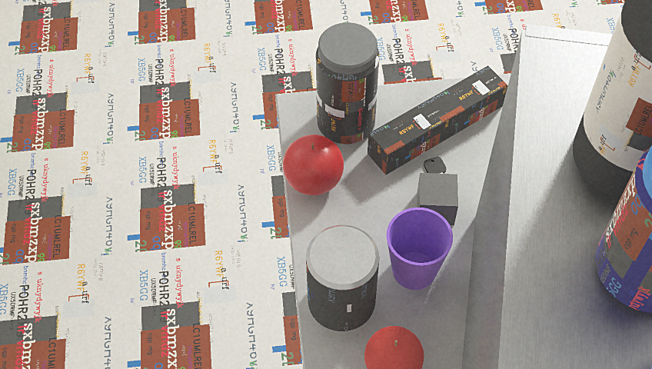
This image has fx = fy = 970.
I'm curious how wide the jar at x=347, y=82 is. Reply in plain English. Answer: The true width of the jar at x=347, y=82 is 6.9 centimeters.
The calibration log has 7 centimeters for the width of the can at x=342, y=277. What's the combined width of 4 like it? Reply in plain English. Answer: Going by the figure you gave, it's 28 centimeters.
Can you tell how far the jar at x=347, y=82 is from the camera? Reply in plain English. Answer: The z-distance from the camera to the jar at x=347, y=82 is 106.5 centimeters.
